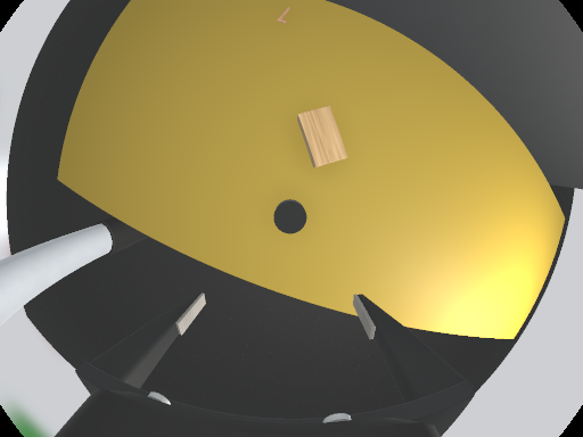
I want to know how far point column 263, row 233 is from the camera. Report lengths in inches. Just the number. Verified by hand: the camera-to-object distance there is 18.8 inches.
18.8
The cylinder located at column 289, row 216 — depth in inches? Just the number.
16.9
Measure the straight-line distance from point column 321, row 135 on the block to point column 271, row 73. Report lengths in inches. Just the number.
7.8
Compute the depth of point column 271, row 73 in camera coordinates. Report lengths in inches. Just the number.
16.1
